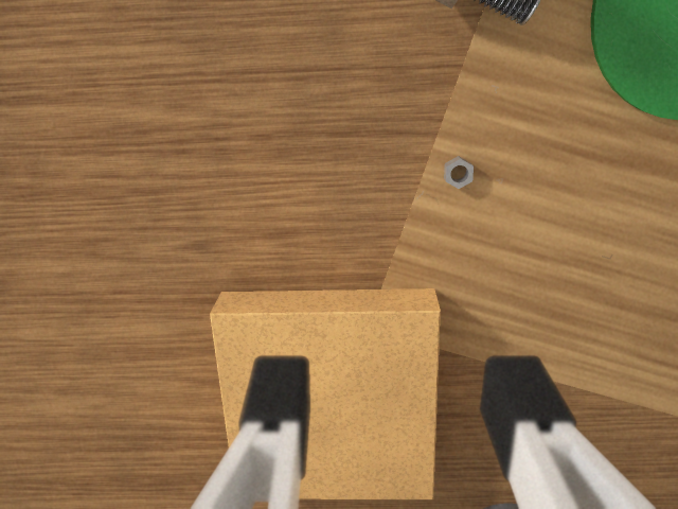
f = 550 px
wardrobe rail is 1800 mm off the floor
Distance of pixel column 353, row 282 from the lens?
Approx. 298 mm
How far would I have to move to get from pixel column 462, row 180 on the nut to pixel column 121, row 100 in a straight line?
Approx. 169 mm
